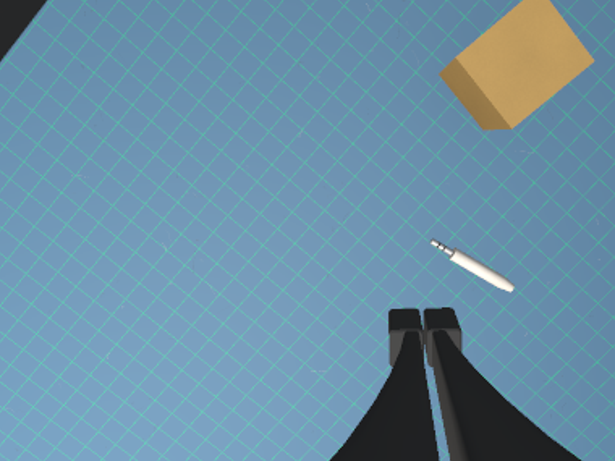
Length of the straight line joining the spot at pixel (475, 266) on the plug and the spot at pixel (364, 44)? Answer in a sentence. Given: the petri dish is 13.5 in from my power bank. From the spot at pixel (475, 266) on the plug to the spot at pixel (364, 44) it is 5.3 in.
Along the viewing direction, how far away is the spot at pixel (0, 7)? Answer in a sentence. The distance from the camera to the spot at pixel (0, 7) is 24.1 in.
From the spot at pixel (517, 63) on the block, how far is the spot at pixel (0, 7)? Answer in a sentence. The distance from the spot at pixel (517, 63) on the block to the spot at pixel (0, 7) is 27.7 in.
